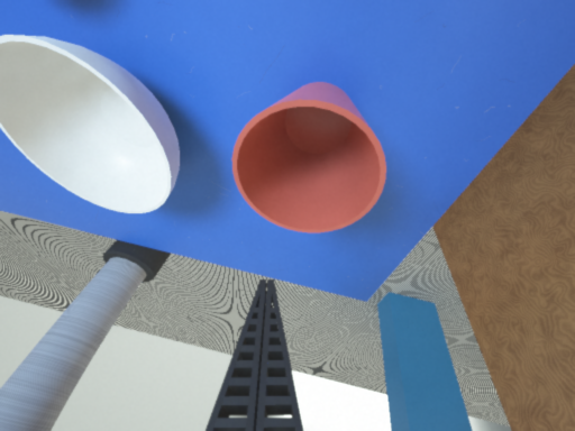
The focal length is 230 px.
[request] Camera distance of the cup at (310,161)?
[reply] I'd estimate 0.209 m.
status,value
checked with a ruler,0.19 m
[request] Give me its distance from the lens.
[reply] That's 0.19 m.
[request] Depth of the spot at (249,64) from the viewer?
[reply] It's 0.163 m away.
